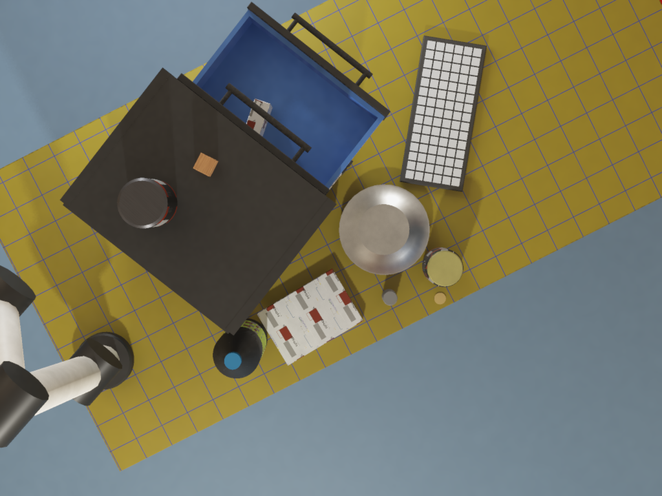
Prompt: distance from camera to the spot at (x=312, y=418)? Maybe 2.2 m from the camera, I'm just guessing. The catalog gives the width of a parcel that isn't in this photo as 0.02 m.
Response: 2.92 m

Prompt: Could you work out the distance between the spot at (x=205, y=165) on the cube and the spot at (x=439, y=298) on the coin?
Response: 0.75 m

